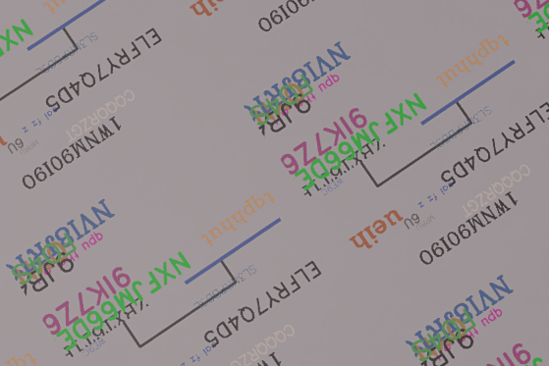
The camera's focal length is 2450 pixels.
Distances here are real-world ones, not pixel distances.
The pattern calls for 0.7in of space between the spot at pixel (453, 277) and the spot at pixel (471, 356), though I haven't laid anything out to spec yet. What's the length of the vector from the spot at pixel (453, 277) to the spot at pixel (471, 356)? 0.6in.
